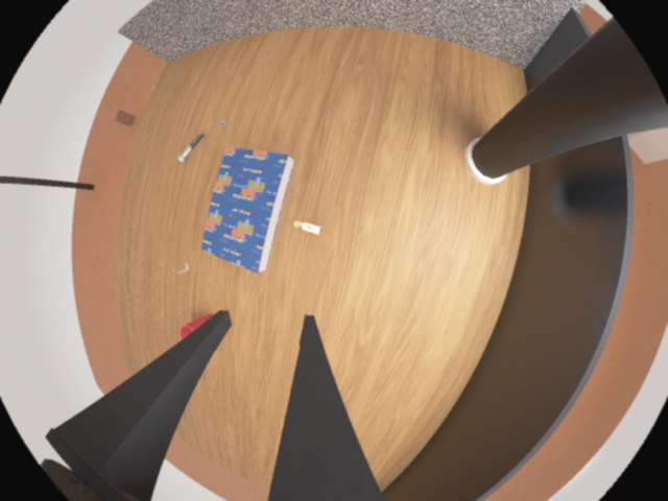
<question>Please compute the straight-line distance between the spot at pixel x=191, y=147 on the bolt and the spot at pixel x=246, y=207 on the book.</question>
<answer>0.264 meters</answer>
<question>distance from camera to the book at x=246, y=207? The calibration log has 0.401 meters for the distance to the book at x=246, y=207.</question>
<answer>0.401 meters</answer>
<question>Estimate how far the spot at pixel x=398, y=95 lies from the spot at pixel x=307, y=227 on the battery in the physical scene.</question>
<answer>0.318 meters</answer>
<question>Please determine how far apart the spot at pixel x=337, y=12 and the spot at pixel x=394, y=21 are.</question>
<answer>0.133 meters</answer>
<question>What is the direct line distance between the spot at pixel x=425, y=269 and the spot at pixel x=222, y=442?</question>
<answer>0.872 meters</answer>
